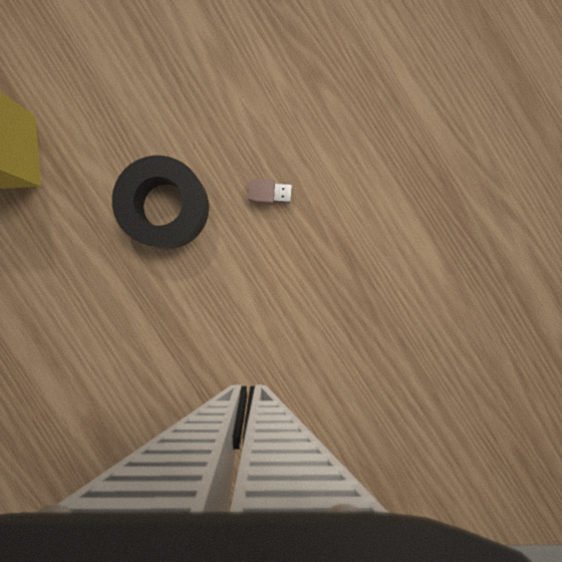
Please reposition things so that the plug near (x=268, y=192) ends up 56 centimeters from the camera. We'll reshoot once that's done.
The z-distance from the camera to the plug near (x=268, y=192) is 23 centimeters.
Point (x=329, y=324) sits 25 centimeters from the camera.
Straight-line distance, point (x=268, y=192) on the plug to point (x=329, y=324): 10 centimeters.
